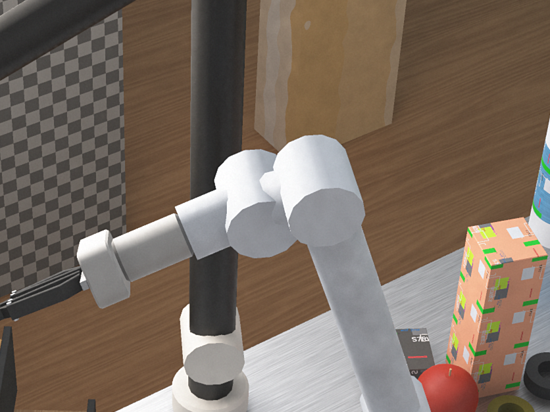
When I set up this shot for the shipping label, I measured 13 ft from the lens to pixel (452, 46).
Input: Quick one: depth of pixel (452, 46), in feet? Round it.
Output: 13 ft
